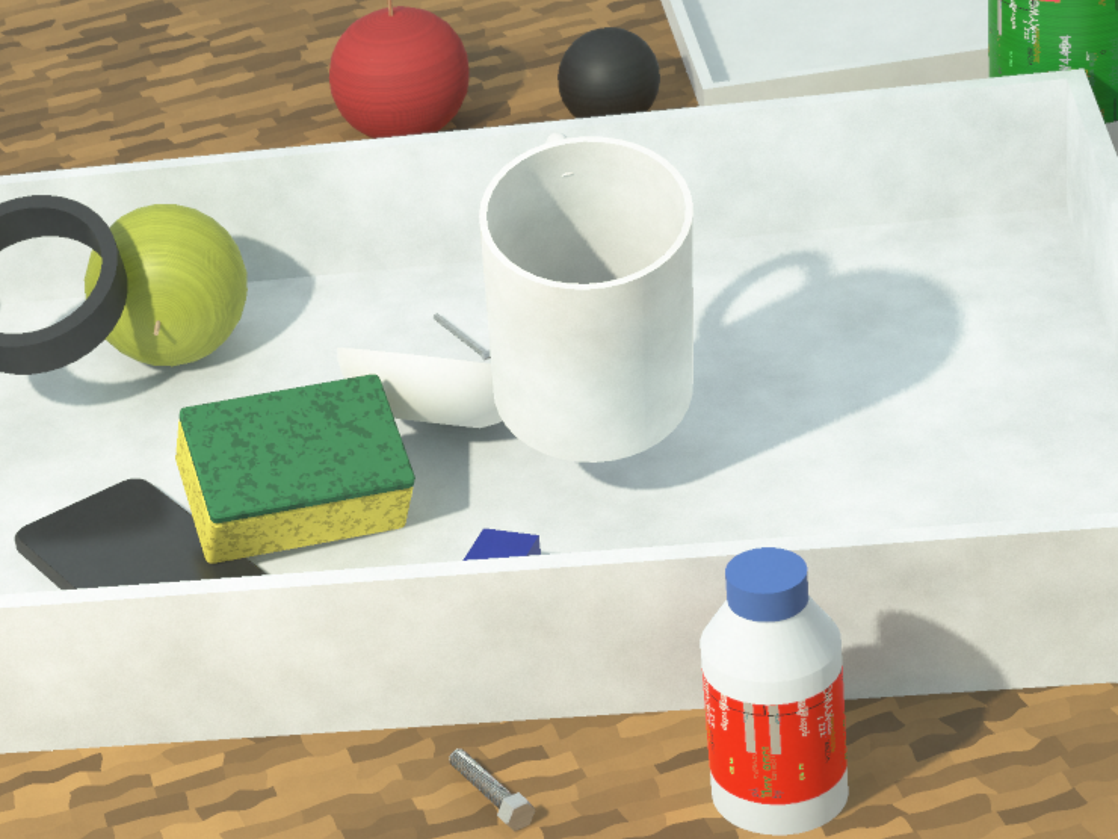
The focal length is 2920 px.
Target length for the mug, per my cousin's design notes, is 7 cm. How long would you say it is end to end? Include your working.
Depth ≈ 127.2 cm
Edges: (586, 138), (586, 461)
Size in pixels = 461 - 138 = 323 px
True size = depth * size in pixels / focal length = 127.2 * 323 / 2920 = 14.1 cm
